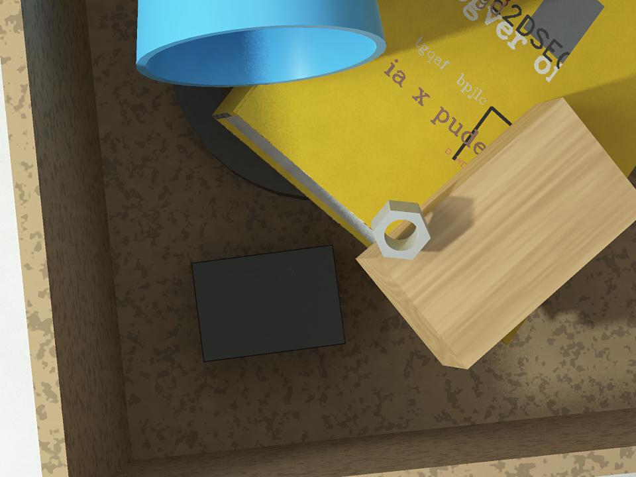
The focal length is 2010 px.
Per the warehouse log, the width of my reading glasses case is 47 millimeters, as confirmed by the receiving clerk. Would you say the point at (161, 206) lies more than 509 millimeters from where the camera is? yes
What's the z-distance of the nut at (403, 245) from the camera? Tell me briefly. The nut at (403, 245) sits 633 millimeters from the camera.
